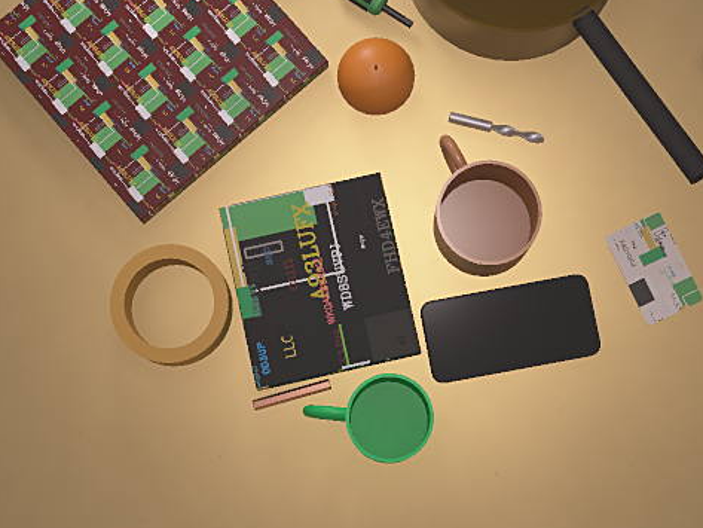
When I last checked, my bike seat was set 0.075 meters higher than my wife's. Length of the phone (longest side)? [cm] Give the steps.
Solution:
Distance from the camera ≈ 154.2 cm
Edge pixels: (427, 343), (593, 313)
Size in pixels = √((593 − 427)² + (343 − 313)²) = 169 px
Focal length ≈ 1790 px
True size = distance from the camera × size in pixels / focal length = 154.2 × 169 / 1790 = 14.6 cm
